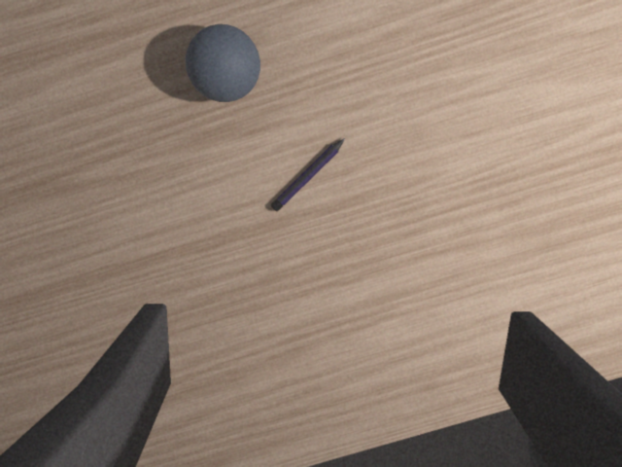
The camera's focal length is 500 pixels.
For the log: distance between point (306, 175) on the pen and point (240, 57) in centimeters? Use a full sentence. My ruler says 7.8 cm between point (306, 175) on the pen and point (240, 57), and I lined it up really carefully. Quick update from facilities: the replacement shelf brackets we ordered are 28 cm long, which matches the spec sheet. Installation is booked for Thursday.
In the real scene, point (306, 175) on the pen and point (240, 57) are separated by 7.8 cm, point to point.

